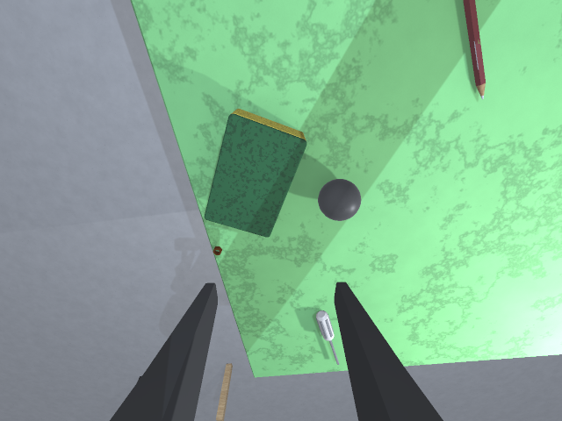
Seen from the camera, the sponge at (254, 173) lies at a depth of 0.23 m.
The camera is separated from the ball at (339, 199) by 0.24 m.
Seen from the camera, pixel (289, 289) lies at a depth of 0.35 m.
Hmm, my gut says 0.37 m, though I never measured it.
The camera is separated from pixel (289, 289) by 0.35 m.
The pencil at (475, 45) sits 0.21 m from the camera.
